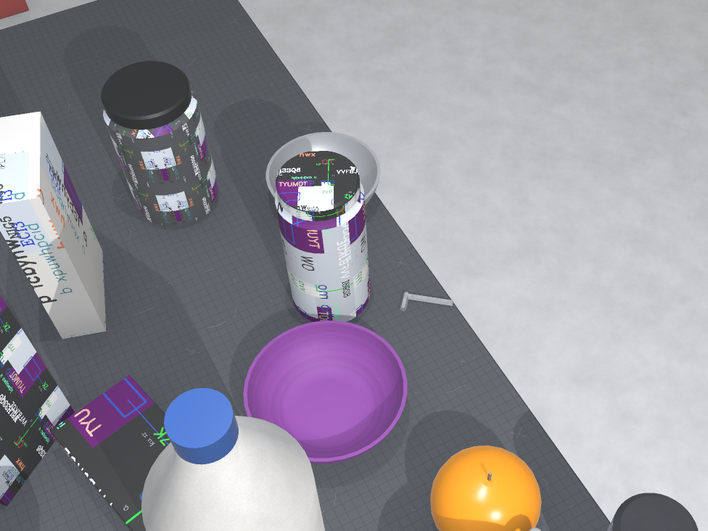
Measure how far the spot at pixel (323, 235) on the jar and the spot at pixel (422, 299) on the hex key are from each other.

5.8 inches

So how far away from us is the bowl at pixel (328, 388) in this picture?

29.7 inches

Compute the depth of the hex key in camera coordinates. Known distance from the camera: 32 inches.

32 inches

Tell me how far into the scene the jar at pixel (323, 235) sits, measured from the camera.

27.3 inches

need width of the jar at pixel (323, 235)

2.7 inches

